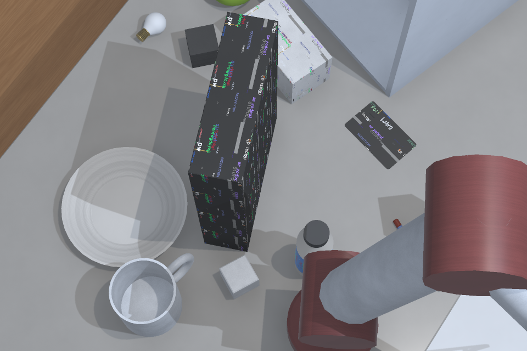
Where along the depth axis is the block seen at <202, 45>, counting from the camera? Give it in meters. 1.33 meters.
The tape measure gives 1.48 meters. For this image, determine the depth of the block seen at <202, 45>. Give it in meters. 1.48 meters.
